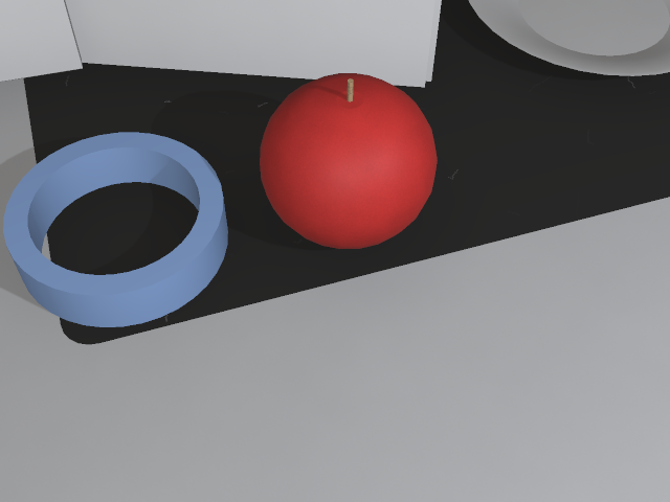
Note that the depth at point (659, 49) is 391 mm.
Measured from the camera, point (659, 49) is 391 mm away.
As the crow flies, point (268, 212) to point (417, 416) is 103 mm.
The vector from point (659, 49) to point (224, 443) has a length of 268 mm.
